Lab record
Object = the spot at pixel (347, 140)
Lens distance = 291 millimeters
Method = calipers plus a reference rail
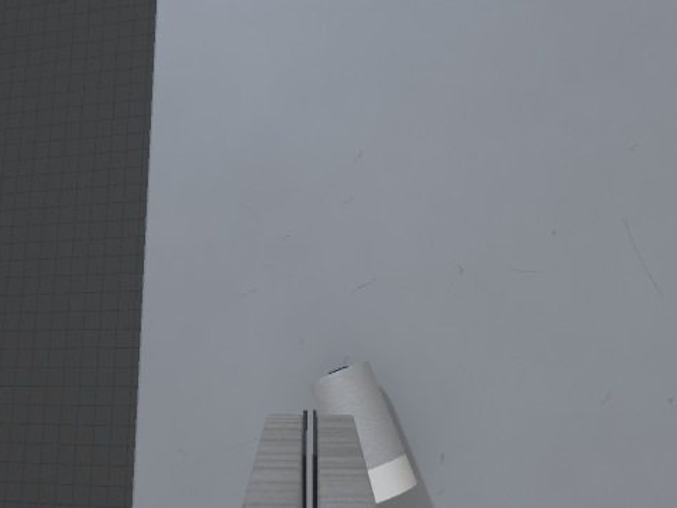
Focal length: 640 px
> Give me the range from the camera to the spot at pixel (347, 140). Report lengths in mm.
291 millimeters.
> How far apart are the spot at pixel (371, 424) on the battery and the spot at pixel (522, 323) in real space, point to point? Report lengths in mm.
74 millimeters.
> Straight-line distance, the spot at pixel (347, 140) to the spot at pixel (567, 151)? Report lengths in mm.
94 millimeters.
